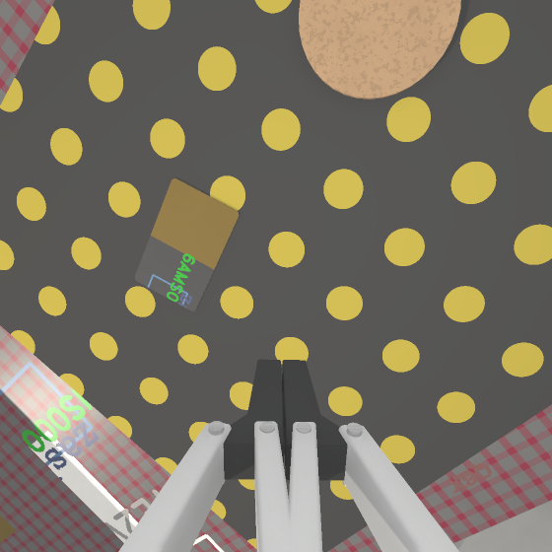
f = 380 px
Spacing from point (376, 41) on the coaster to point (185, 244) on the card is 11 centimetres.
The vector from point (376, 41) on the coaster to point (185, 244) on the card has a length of 11 centimetres.
